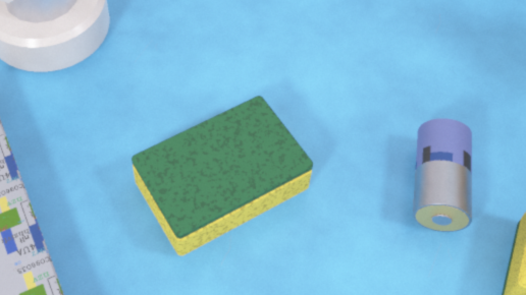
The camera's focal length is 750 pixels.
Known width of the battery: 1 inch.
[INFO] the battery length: 2.1 inches
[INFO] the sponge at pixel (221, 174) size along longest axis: 3 inches
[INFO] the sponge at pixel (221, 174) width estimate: 2.1 inches
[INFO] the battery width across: 1 inch
